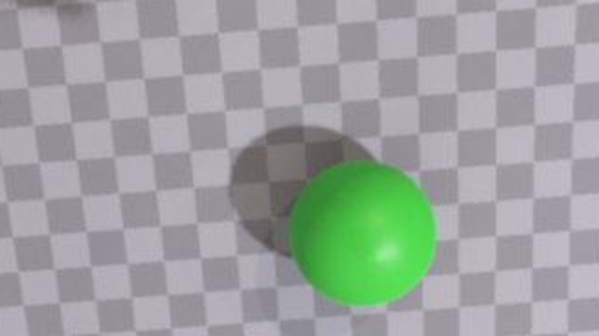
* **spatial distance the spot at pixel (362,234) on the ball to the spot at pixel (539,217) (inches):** 2.8
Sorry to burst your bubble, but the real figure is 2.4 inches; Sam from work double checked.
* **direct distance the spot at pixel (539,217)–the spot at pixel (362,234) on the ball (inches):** 2.4
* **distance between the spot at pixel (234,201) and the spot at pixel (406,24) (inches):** 2.4
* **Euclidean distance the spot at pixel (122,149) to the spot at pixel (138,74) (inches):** 0.8
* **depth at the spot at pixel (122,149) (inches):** 8.6
